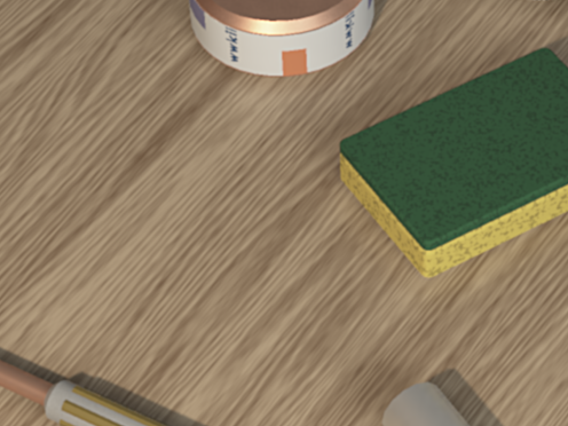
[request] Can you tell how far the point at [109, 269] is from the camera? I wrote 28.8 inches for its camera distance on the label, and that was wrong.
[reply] The camera is 44.4 inches from the point at [109, 269].
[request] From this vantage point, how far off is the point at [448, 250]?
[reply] Looks like 43.6 inches.
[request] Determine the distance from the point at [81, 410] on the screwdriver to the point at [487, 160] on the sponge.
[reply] Roughly 8.2 inches in a straight line.
